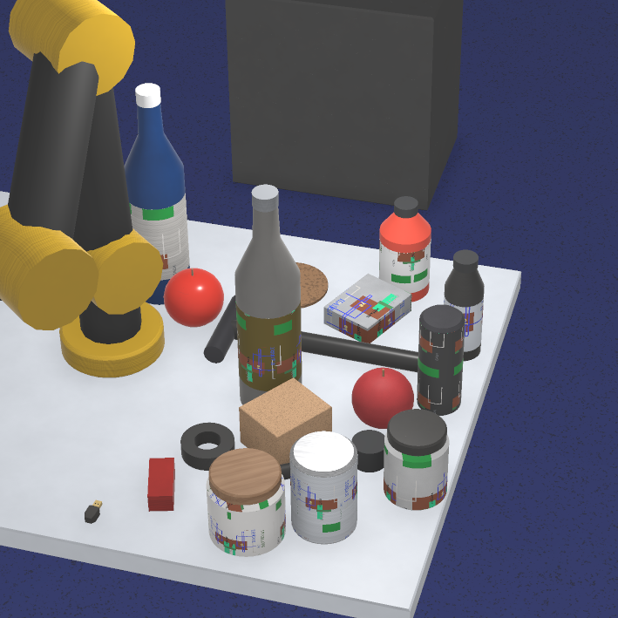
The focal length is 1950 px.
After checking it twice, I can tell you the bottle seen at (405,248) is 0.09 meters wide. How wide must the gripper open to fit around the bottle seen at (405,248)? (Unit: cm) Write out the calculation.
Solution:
Physical size = 9.0 cm (given)
There's nothing to calculate: the width is 9.0 cm.
